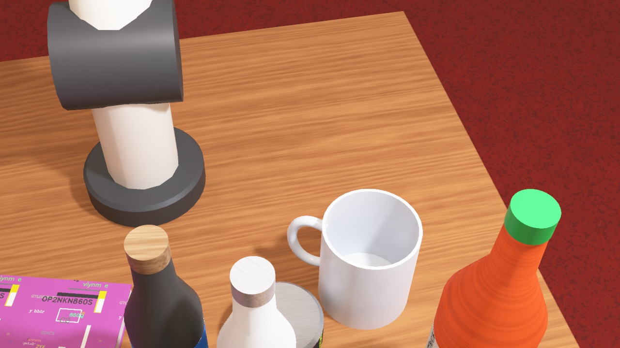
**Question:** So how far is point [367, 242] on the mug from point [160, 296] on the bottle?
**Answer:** About 28.9 cm

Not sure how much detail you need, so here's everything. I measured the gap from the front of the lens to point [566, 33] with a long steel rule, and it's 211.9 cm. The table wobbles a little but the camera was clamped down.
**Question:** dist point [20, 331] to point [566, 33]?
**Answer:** About 183.4 cm

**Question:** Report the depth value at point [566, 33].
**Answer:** 211.9 cm

